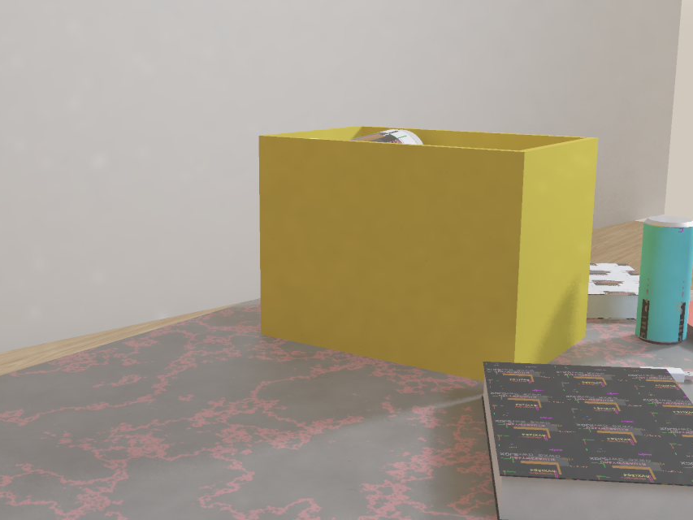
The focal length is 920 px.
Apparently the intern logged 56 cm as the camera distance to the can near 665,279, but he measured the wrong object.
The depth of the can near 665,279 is 98 cm.
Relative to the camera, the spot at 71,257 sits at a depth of 304 cm.
